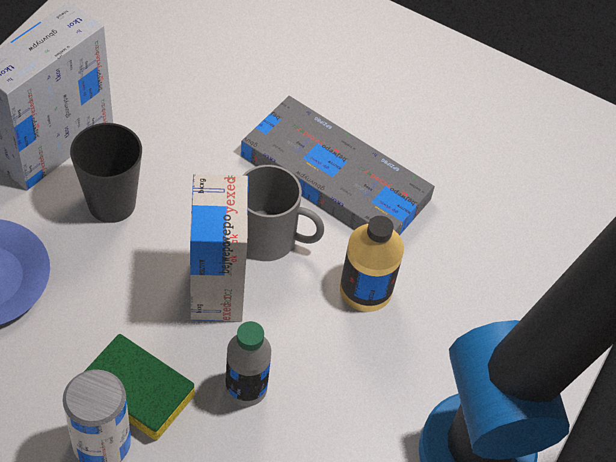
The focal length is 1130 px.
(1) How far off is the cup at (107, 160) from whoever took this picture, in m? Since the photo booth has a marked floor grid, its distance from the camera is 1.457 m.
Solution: The depth is 1.457 m.
